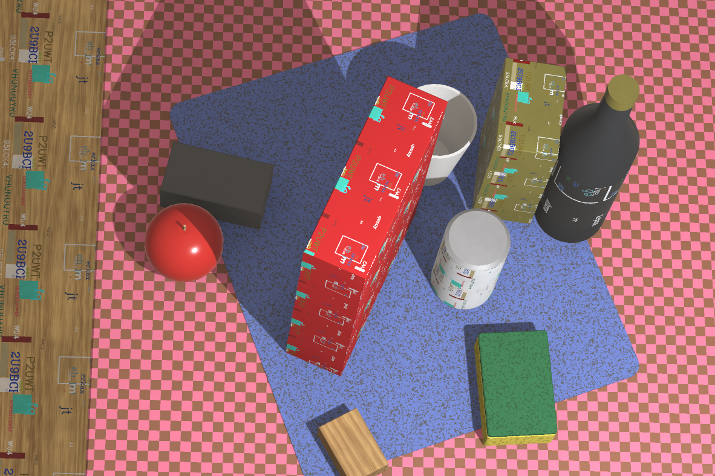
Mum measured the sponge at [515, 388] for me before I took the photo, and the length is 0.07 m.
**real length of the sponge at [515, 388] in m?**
0.07 m

